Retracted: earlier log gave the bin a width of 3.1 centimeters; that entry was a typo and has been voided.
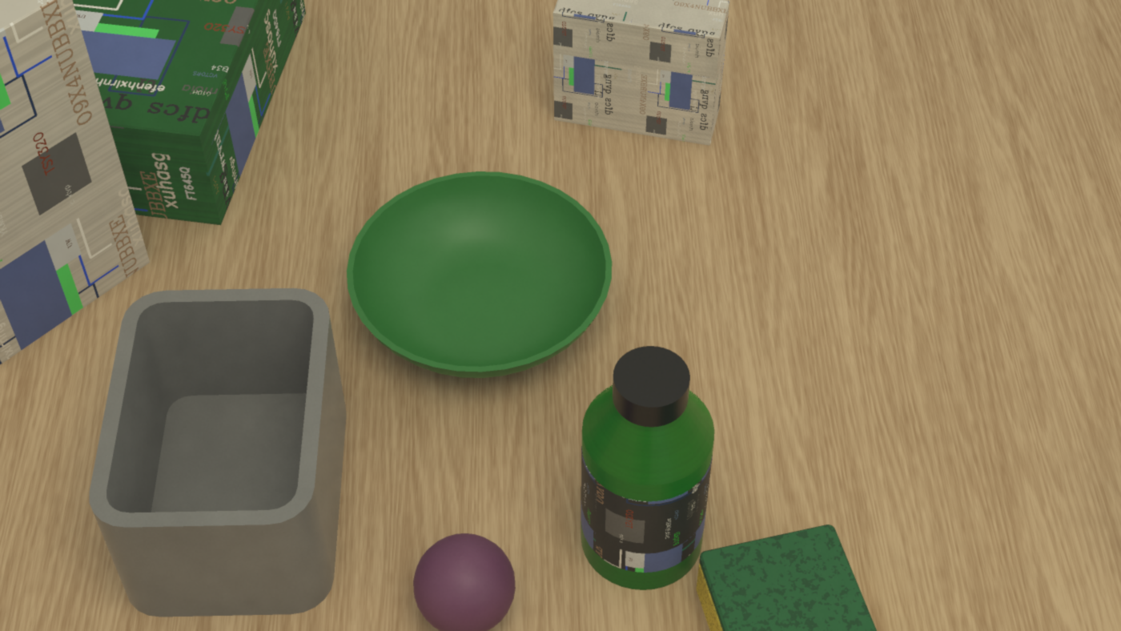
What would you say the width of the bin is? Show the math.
Distance from the camera ≈ 70.8 cm
Edges: (97, 452), (343, 452)
Apparent size = 343 - 97 = 246 px
Focal length ≈ 1660 px
Actual size = distance from the camera · apparent size / focal length = 70.8 · 246 / 1660 = 10.5 cm
